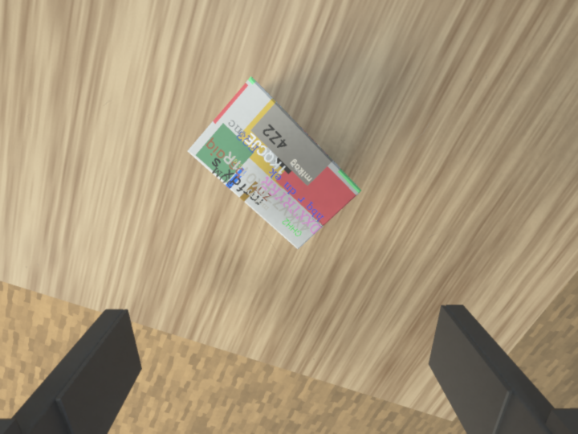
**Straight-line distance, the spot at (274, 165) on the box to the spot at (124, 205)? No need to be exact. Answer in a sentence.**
My estimate is 13 cm.

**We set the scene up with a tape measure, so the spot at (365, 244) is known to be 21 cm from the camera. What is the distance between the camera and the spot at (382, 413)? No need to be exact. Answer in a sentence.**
That's 155 cm.

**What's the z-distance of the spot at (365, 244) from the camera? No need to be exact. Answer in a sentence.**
I'll go with the given 21 cm.

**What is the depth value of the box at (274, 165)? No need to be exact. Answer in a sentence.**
The depth is 12 cm.

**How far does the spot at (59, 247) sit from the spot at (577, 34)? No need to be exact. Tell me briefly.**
35 cm

